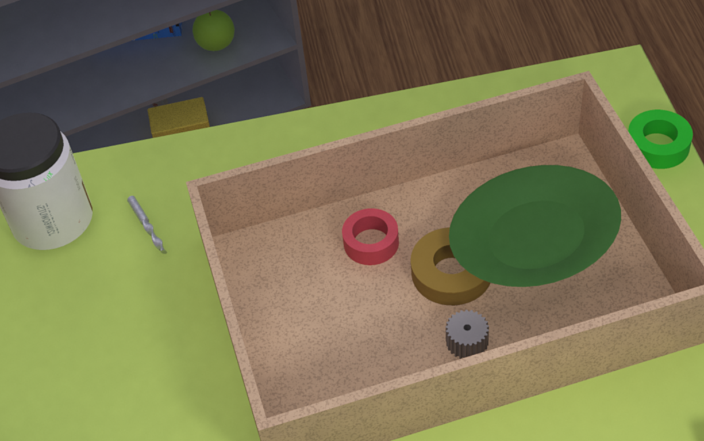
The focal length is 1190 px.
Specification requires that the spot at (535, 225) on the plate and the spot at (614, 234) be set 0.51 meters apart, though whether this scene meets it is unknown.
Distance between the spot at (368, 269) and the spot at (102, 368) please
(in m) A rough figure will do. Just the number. 0.25
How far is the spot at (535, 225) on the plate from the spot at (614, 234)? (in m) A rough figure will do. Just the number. 0.08
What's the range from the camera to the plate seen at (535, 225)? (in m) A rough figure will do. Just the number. 1.03
